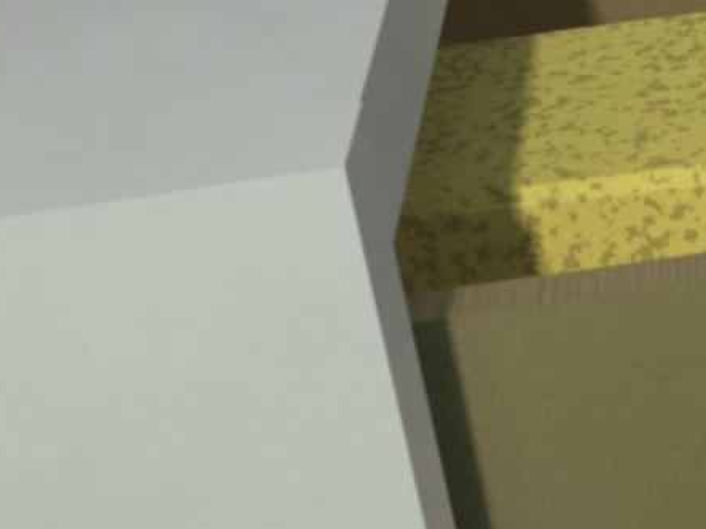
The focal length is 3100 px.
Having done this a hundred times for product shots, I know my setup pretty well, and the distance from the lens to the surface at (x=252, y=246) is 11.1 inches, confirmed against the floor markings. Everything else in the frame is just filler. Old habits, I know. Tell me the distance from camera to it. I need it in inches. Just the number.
11.1
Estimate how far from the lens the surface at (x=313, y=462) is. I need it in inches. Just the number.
11.4
